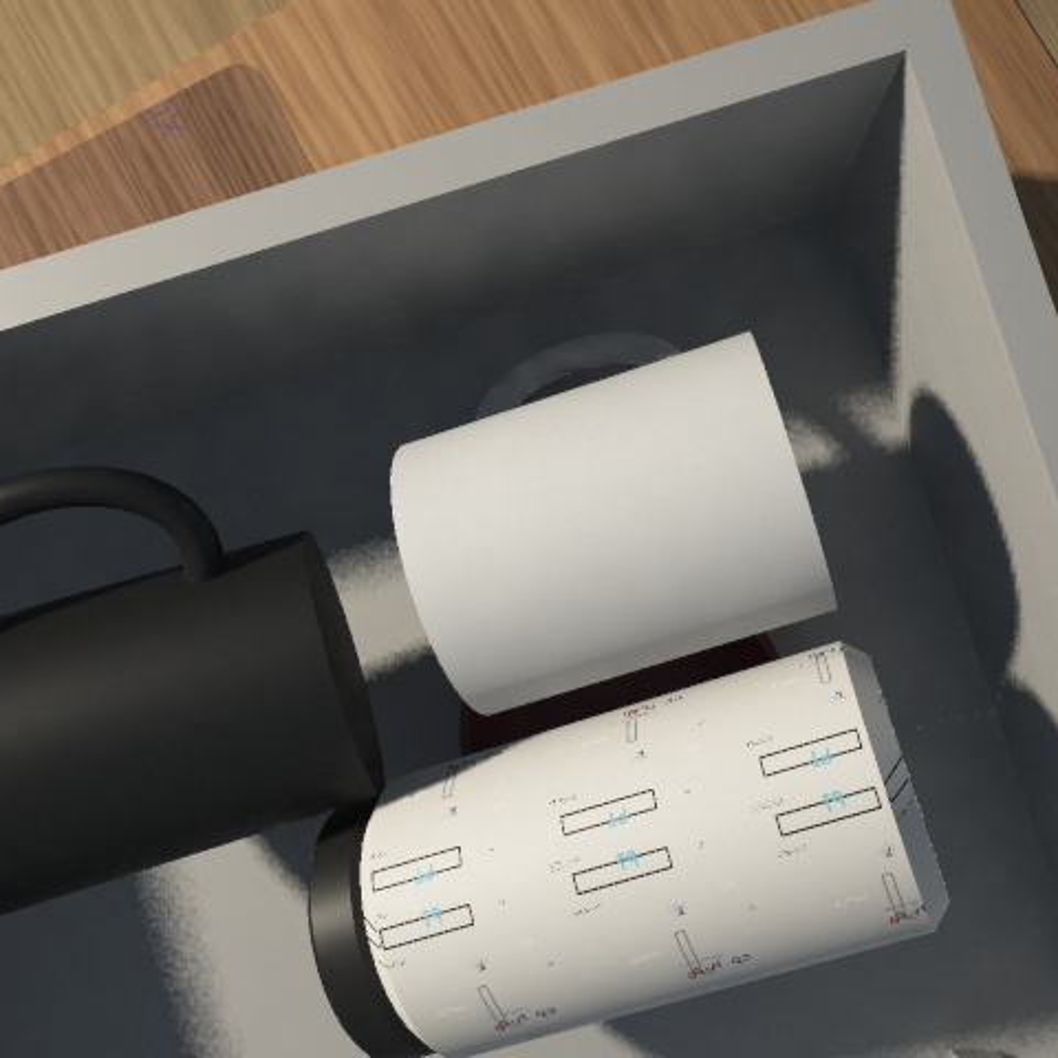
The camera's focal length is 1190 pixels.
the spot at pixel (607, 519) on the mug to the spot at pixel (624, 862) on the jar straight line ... 0.08 m
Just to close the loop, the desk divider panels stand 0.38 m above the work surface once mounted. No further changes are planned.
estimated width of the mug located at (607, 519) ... 0.1 m
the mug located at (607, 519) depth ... 0.29 m
